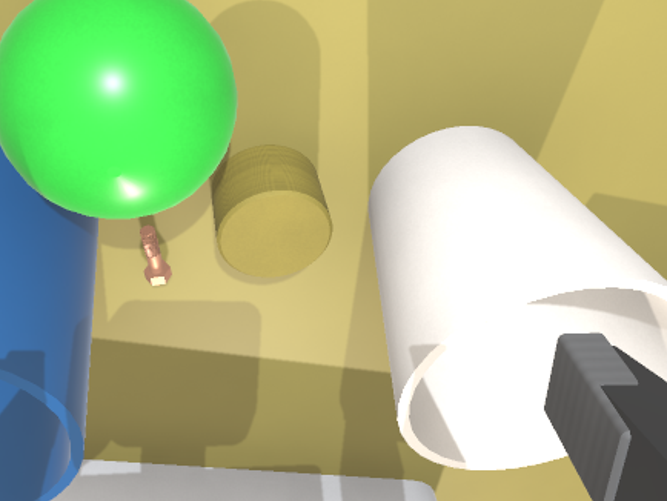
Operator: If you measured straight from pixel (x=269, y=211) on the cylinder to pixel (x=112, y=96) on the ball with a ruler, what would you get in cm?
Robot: 7.3 centimetres
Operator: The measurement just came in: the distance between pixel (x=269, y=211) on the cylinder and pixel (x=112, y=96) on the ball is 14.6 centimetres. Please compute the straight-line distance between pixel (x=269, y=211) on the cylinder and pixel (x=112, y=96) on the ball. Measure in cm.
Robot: 14.6 centimetres
